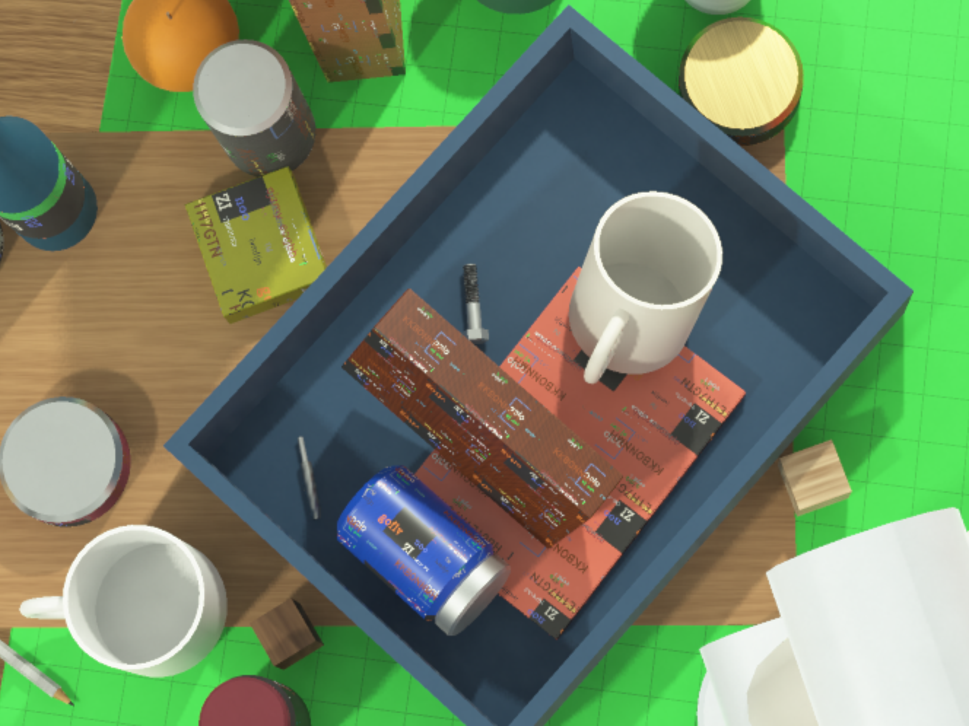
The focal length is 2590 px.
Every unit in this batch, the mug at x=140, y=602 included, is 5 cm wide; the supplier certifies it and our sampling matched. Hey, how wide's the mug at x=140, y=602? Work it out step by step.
Physical span ≈ 5.0 cm (as stated)
There's nothing to calculate: the width is 5.0 cm.
